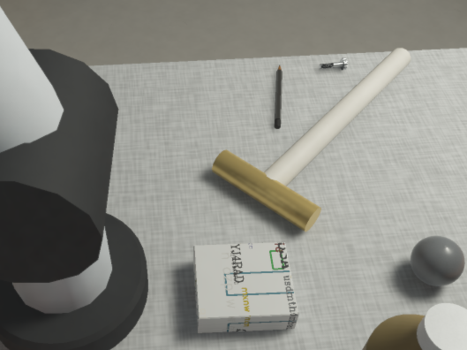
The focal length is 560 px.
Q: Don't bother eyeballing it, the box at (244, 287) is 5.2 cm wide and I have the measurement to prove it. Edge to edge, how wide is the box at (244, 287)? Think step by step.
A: Actual size = 5.2 cm (as stated)
No estimate is needed, so the answer is 5.2 cm.
